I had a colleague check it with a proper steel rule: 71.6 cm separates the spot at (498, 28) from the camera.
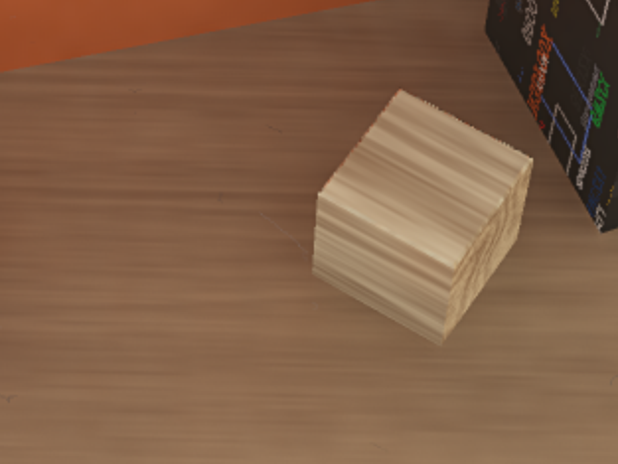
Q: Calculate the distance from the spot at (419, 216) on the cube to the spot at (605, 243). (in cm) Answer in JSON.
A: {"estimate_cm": 7.8}
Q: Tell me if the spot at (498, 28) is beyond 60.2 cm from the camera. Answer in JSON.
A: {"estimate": true}
